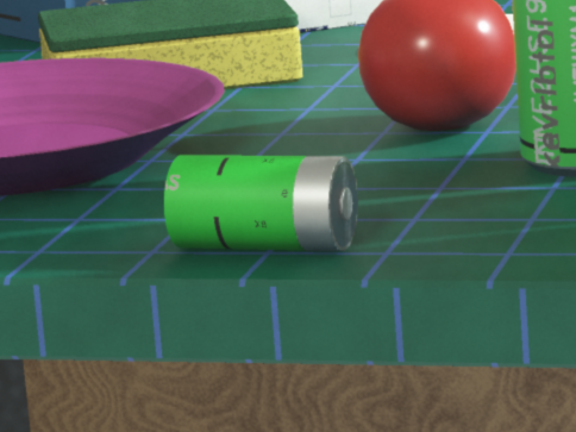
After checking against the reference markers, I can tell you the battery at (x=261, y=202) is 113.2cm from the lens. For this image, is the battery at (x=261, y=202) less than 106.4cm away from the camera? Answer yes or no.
No
